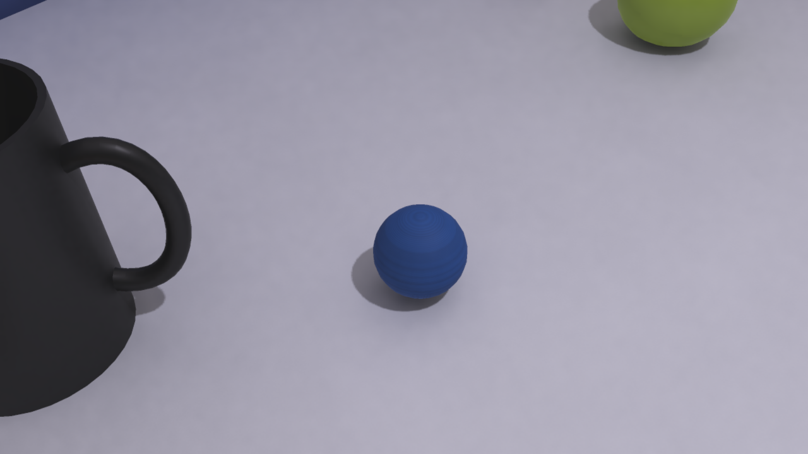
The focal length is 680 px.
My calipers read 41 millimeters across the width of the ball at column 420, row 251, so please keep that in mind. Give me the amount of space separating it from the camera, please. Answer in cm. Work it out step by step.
Physical span = 4.1 cm (your figure)
Opposite edges: (373, 251), (466, 251)
Apparent span = 466 - 373 = 93 px
Distance = focal length * physical span / apparent span = 680 * 4.1 / 93 = 30.0 cm
